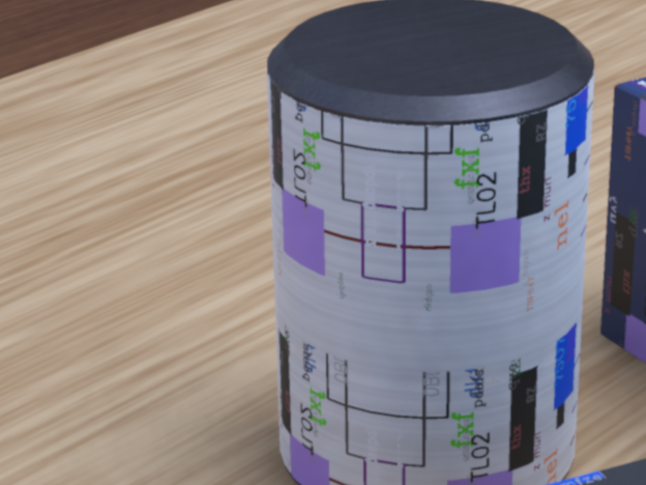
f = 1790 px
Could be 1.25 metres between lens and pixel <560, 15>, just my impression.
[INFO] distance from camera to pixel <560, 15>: 0.758 metres.
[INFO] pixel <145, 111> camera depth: 0.668 metres.
